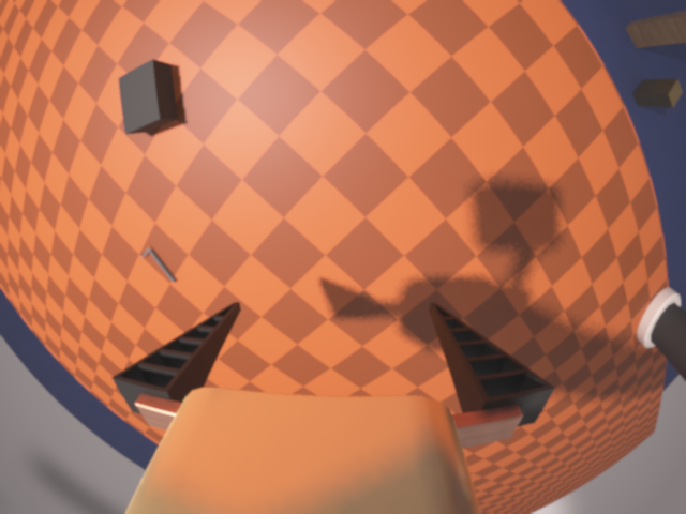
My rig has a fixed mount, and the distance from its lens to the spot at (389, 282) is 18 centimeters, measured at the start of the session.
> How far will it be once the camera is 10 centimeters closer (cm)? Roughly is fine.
8 centimeters
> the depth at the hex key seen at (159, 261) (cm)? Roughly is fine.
18 centimeters
